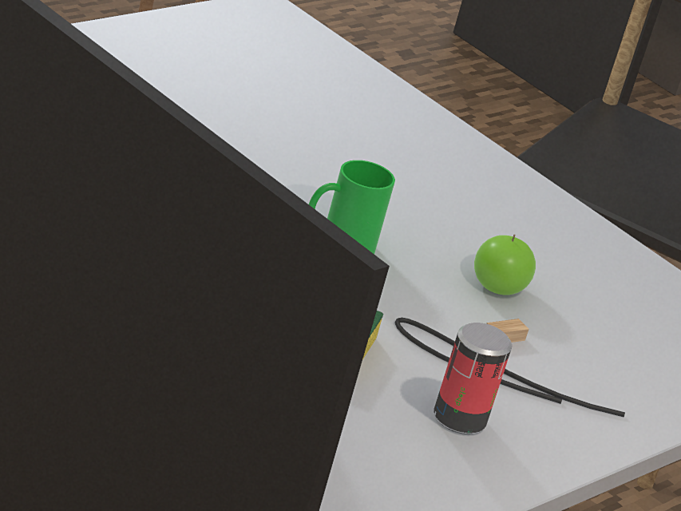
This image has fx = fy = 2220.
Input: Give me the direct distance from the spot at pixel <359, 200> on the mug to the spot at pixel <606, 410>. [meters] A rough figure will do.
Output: 0.4 m.
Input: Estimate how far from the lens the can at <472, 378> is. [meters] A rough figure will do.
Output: 2.6 m.
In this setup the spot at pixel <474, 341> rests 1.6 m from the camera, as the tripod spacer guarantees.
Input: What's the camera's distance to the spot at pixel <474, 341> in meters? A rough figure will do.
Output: 1.6 m.
